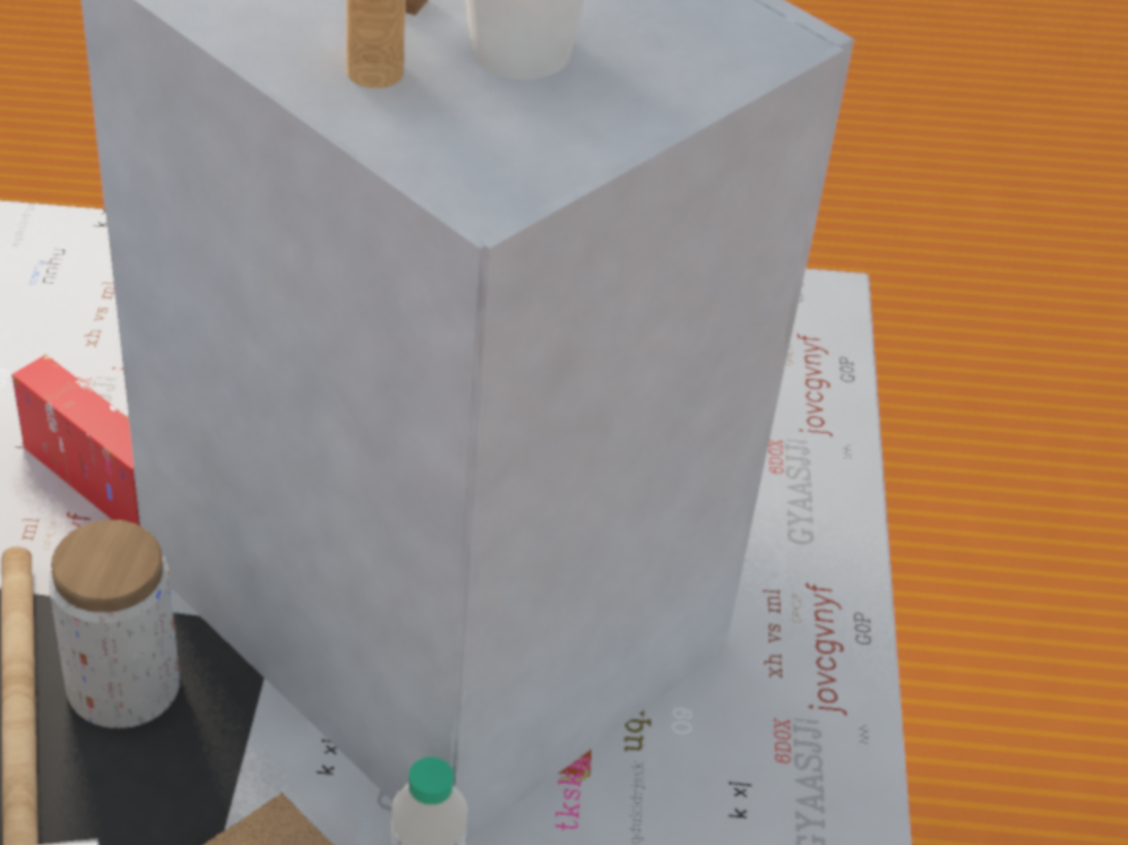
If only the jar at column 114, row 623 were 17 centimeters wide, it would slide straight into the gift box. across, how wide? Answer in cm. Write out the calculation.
Depth ≈ 144.9 cm
Endpoints: (56, 629), (172, 618)
Size in pixels = √((172 − 56)² + (629 − 618)²) = 117 px
Focal length ≈ 2000 px
True size = depth × size in pixels / focal length = 144.9 × 117 / 2000 = 8.5 cm
